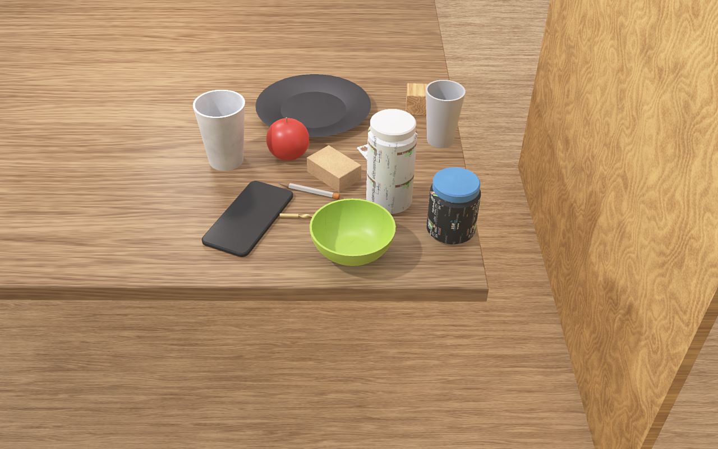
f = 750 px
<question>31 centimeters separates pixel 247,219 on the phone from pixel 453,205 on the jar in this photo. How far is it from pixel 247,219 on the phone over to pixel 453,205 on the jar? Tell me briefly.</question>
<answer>31 centimeters, going by the figure you gave.</answer>
